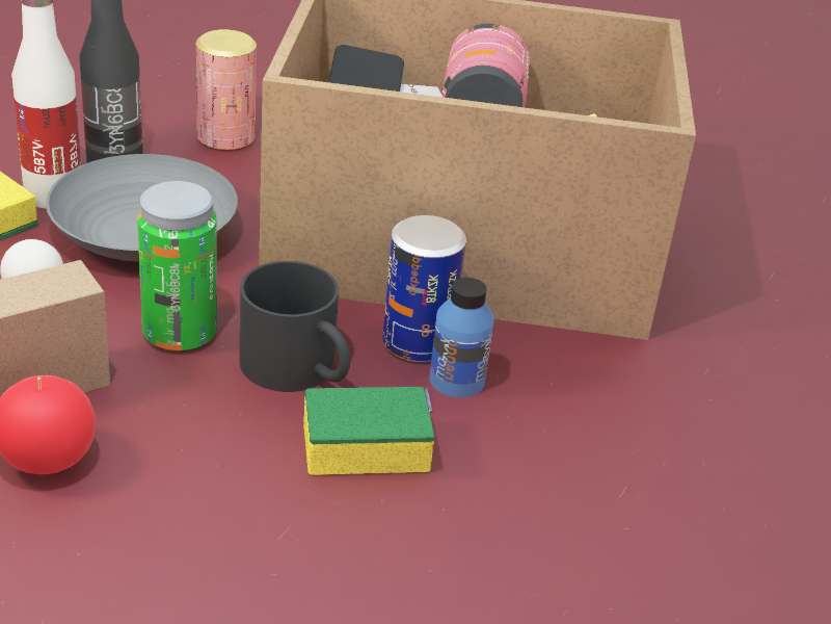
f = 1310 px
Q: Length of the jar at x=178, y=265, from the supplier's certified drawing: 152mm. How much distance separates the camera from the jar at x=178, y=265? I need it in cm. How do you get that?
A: True span ≈ 15.2 cm, as given
Edge pixels: (177, 181), (177, 351)
Span in pixels = 351 - 181 = 170 px
Depth = focal length × true span / span in pixels = 1310 × 15.2 / 170 = 117.1 cm
